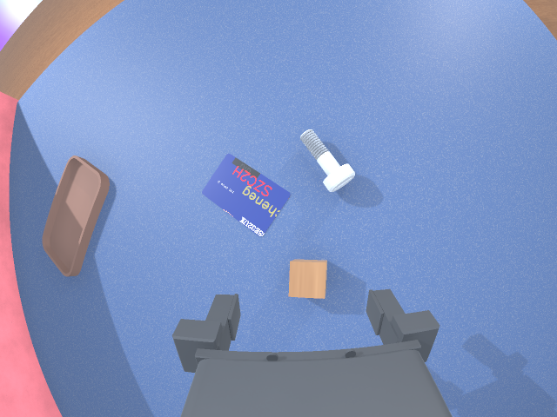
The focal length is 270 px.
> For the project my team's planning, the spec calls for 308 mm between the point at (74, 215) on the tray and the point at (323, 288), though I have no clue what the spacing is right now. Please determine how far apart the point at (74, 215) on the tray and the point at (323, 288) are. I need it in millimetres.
373 mm
